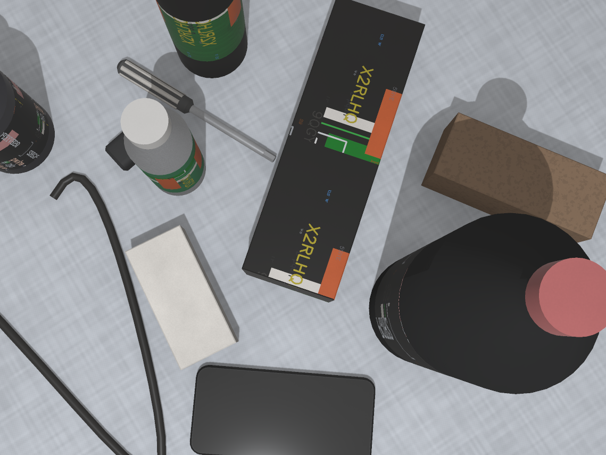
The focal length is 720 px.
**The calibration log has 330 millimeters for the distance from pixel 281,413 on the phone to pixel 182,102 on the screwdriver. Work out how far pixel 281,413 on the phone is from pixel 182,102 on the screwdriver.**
330 millimeters

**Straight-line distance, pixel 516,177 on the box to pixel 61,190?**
It comes to 455 millimeters.

